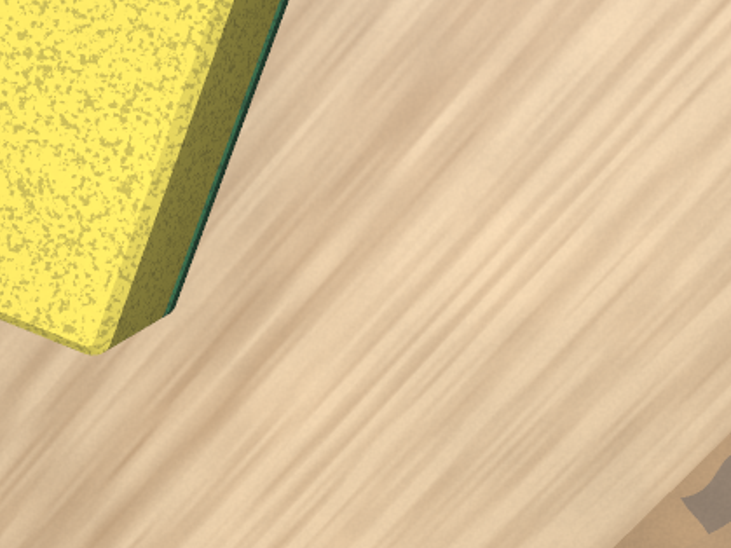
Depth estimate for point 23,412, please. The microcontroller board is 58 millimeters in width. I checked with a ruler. 174 millimeters
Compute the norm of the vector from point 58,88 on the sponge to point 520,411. 105 millimeters
